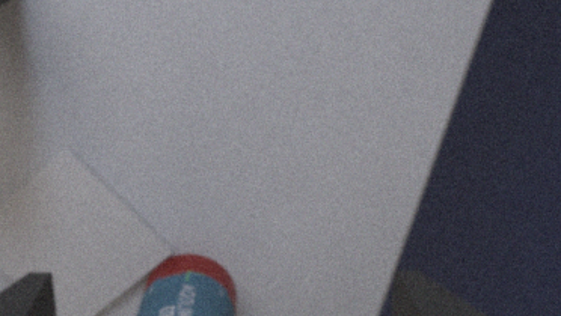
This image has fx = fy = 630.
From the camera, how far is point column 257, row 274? about 28.8 cm
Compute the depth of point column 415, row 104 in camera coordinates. about 26.2 cm
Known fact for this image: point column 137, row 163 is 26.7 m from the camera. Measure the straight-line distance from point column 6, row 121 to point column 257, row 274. about 12.9 cm
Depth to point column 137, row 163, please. About 26.7 cm, going by the photo. Is 26.7 m a typo?
